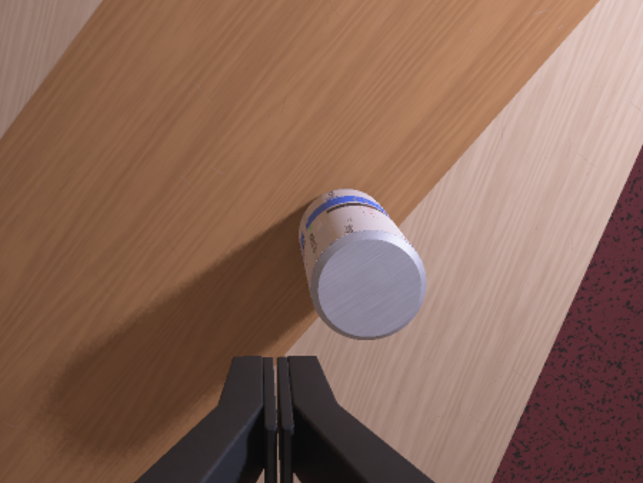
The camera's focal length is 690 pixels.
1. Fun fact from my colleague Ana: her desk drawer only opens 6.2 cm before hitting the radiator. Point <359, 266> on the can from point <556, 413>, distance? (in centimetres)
103.3 centimeters.
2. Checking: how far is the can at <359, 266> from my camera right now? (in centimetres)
38.4 centimeters.
